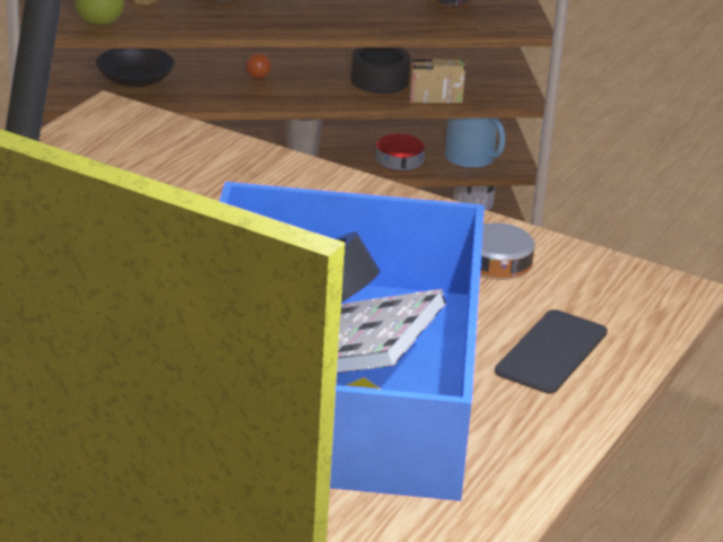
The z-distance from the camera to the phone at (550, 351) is 215 cm.
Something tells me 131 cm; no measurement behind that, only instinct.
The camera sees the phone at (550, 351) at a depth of 215 cm.
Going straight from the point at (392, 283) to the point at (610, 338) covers 26 cm.
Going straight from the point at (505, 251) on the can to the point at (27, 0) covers 63 cm.
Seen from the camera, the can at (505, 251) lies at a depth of 228 cm.
